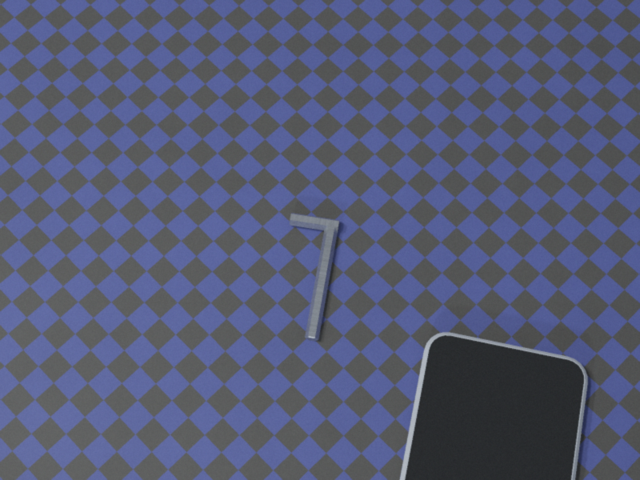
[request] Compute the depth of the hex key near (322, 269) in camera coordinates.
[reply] 20.9 inches
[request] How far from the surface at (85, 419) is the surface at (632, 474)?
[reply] 9.8 inches
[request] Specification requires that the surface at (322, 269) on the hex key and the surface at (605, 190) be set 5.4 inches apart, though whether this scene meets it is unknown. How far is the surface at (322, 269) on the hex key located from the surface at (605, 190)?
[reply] 5.8 inches
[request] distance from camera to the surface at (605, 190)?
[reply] 21.7 inches
